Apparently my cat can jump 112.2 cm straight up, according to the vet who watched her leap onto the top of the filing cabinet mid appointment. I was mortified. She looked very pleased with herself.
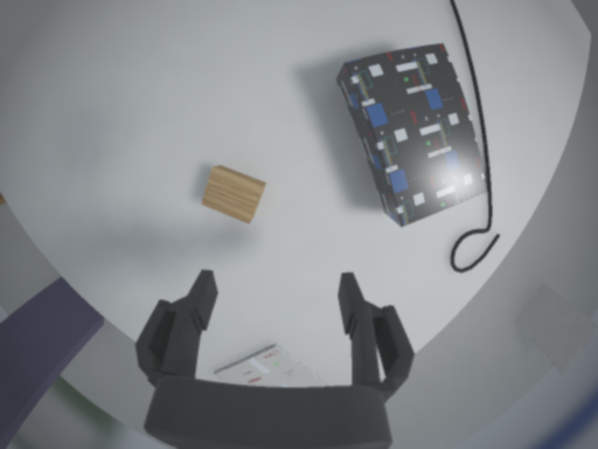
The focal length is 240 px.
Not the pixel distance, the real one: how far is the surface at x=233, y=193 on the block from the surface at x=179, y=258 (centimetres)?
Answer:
~11.9 cm.
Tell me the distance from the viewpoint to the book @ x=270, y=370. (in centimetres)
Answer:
~30.6 cm.
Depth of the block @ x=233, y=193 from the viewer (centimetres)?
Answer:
~21.4 cm.
